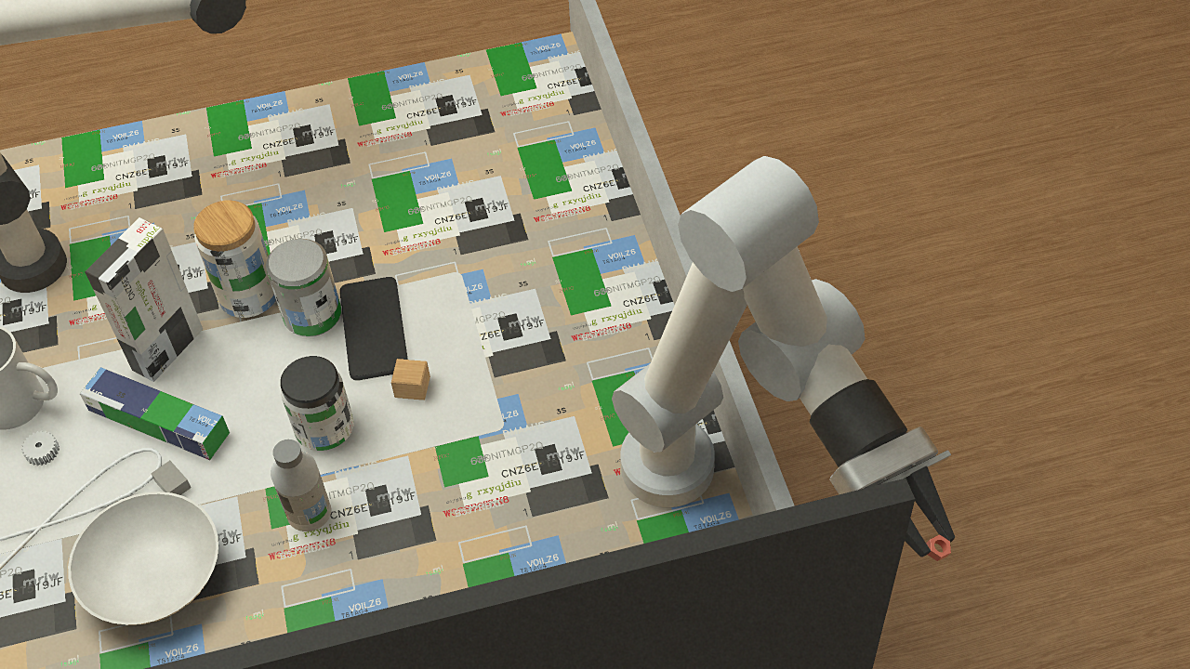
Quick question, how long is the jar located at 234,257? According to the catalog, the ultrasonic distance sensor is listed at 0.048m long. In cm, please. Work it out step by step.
Distance ≈ 190.3 cm
Opposite edges: (217, 202), (253, 315)
Apparent size = √((253 − 217)² + (315 − 202)²) = 119 px
Focal length ≈ 1550 px
Real size = distance × apparent size ÷ focal length = 190.3 × 119 ÷ 1550 = 14.6 cm
